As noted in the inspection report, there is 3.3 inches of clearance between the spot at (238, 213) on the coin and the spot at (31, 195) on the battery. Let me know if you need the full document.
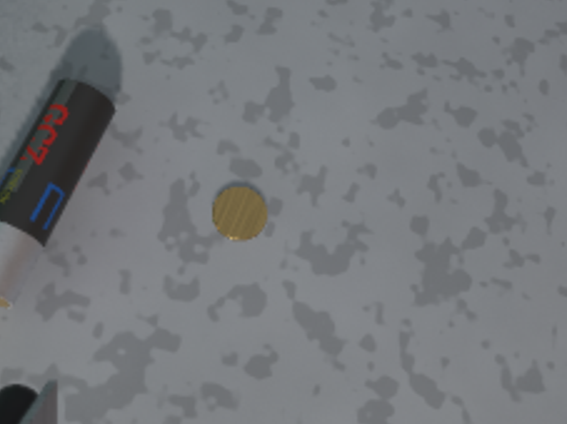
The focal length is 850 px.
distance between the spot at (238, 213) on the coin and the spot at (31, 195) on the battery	3.3 inches
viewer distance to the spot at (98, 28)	14.6 inches
